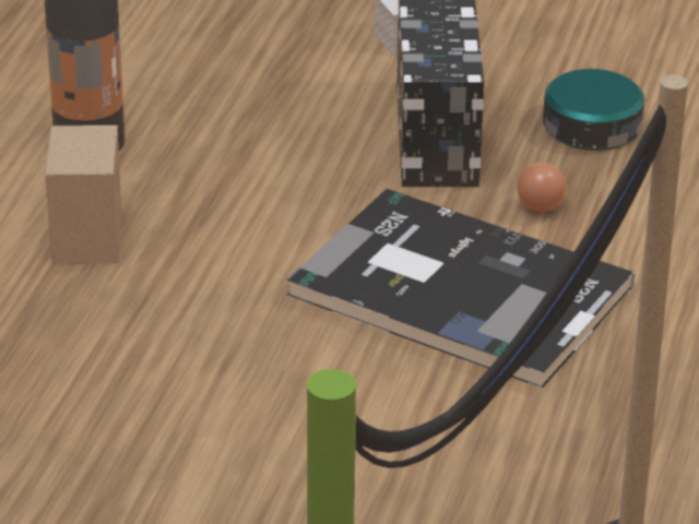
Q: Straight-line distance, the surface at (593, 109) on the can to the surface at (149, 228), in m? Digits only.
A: 0.39
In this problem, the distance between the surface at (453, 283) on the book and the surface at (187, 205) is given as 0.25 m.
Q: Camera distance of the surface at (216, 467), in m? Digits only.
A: 1.79
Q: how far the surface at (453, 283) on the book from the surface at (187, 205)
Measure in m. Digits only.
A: 0.25
